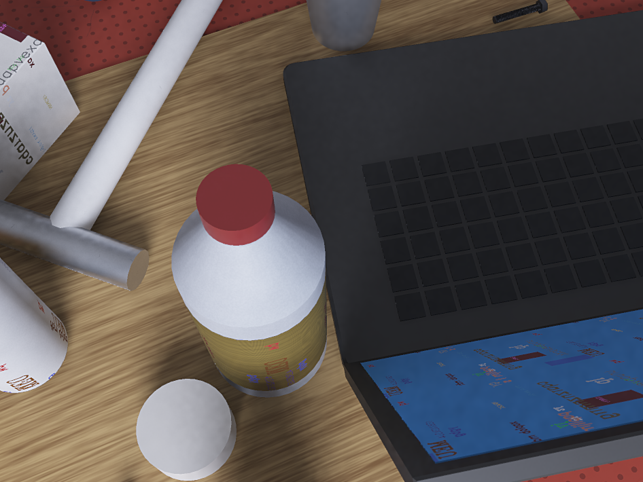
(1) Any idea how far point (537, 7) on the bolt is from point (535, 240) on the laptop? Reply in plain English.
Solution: Between point (537, 7) on the bolt and point (535, 240) on the laptop, the distance is 0.201 metres.
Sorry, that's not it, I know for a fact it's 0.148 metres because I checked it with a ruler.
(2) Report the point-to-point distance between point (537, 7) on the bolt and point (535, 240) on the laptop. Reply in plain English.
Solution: The segment joining point (537, 7) on the bolt and point (535, 240) on the laptop has a length of 0.148 metres.
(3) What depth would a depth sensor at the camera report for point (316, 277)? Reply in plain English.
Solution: The z-distance from the camera to point (316, 277) is 0.241 metres.
